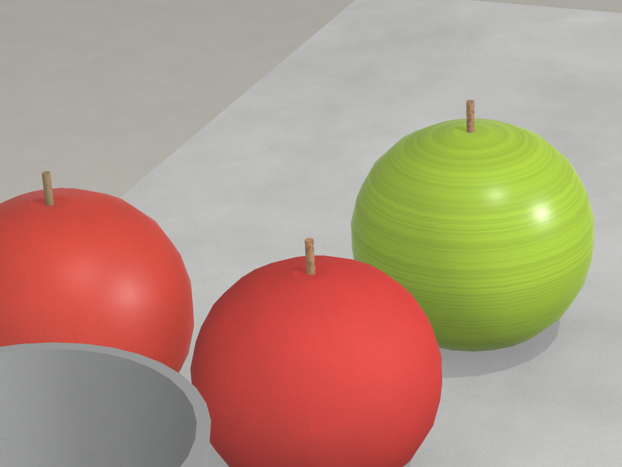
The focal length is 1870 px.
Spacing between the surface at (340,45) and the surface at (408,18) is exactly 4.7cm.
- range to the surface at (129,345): 53.7cm
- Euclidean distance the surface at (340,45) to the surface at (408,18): 4.7cm
